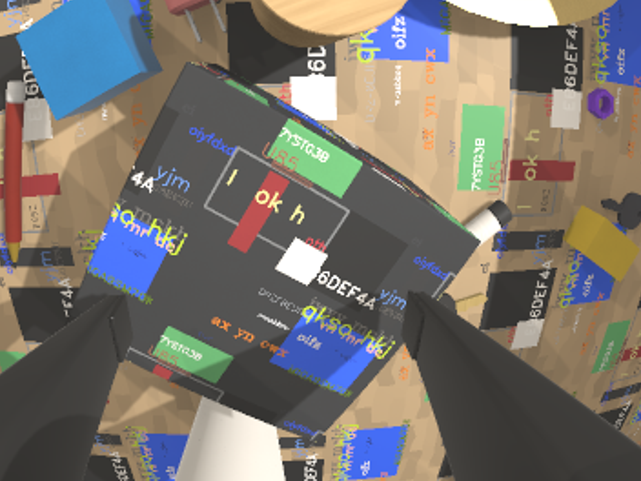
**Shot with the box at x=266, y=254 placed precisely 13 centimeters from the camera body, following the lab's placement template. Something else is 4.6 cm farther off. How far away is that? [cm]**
17.6 cm

